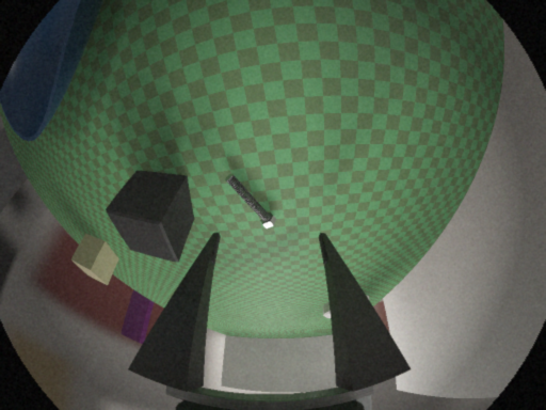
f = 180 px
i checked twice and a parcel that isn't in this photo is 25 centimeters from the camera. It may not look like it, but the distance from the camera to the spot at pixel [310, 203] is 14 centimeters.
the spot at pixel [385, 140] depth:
10 centimeters
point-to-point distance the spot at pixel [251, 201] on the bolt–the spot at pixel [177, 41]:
11.4 centimeters
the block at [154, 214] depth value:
9.2 centimeters
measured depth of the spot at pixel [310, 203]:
14 centimeters
